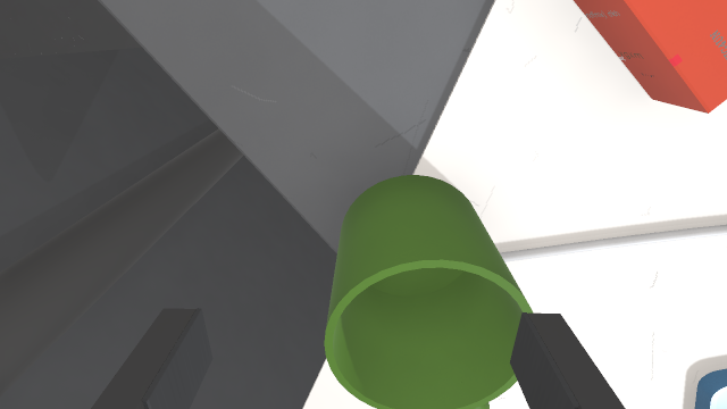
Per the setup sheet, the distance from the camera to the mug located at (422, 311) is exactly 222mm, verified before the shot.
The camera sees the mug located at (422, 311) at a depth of 222mm.
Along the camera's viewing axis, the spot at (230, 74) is 188mm out.
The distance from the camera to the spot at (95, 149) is 584mm.
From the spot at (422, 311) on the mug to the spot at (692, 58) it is 171mm.
